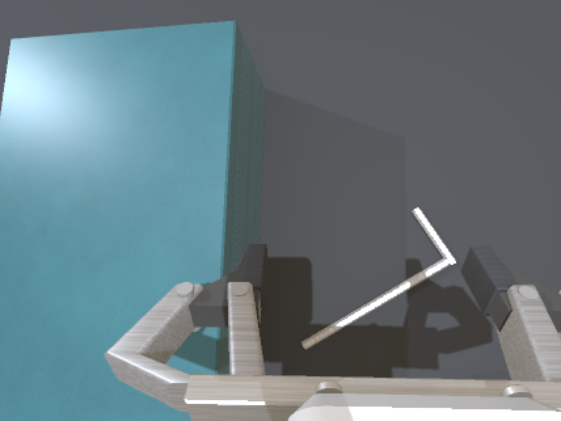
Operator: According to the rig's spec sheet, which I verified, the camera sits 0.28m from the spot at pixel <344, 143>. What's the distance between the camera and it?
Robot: 0.28m
